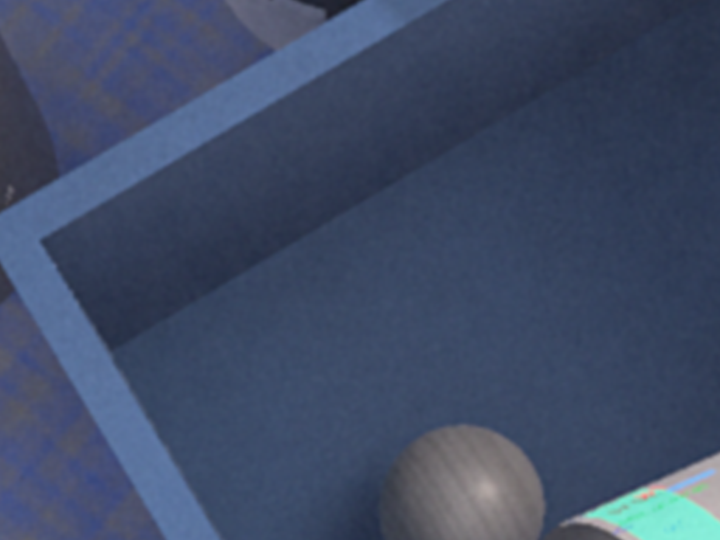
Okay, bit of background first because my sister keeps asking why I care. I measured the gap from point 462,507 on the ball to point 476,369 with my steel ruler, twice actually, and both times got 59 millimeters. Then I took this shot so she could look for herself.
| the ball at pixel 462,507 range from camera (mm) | 538 |
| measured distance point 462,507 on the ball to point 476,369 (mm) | 59 |
